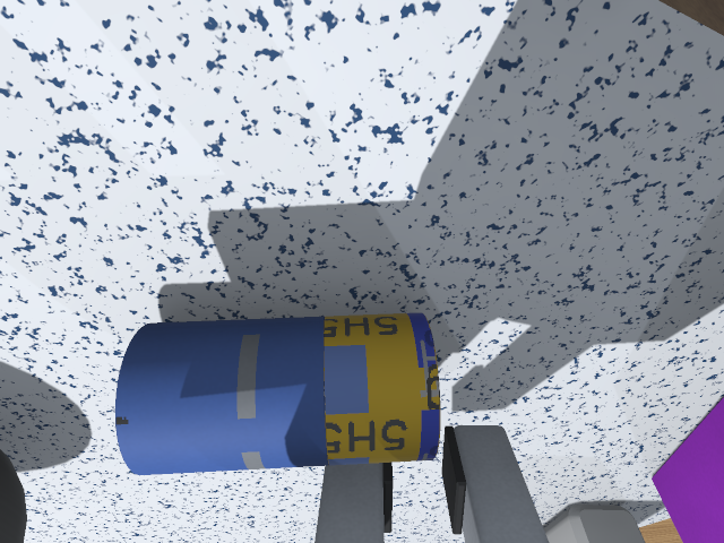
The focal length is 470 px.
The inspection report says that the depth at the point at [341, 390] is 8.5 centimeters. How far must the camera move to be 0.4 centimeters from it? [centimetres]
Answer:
Going by the figure you gave, it's 8.1 centimeters.
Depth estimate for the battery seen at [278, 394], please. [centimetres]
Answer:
Depth: 8.4 centimeters.
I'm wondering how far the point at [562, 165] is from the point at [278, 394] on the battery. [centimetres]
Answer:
6.5 centimeters
